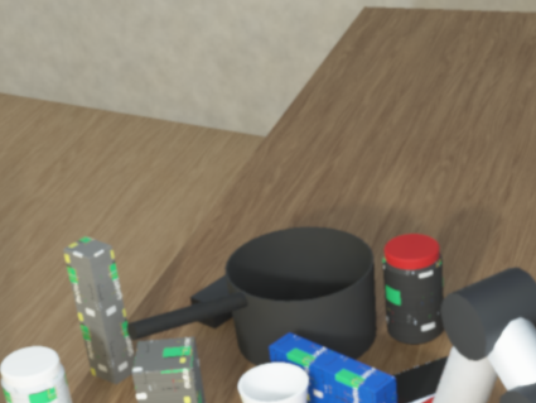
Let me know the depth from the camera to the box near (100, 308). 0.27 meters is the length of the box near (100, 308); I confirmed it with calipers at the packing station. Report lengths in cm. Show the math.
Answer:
True size ~ 27.0 cm (as stated)
Edges: (84, 236), (118, 383)
Apparent size = sqrt((118 - 84)**2 + (383 - 236)**2) = 151 px
Focal length ~ 1260 px
Distance = focal length * true size / apparent size = 1260 * 27.0 / 151 = 225.3 cm
